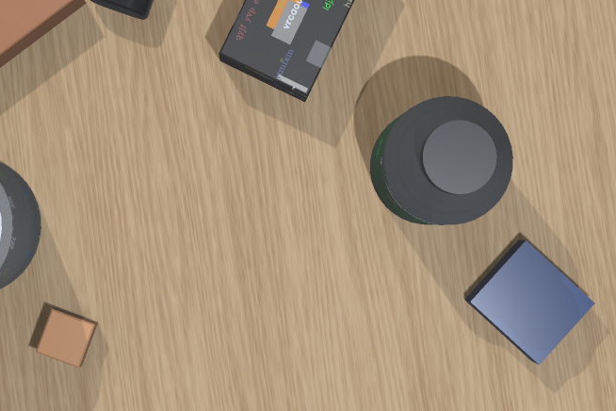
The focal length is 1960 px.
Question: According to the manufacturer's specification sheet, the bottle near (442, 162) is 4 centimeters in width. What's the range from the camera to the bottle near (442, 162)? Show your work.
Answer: Actual size = 4.0 cm (your figure)
Edges: (441, 97), (441, 224)
Size in the image = 224 - 97 = 127 px
Distance from the camera = focal length * actual size / size in the image = 1960 * 4.0 / 127 = 61.7 cm
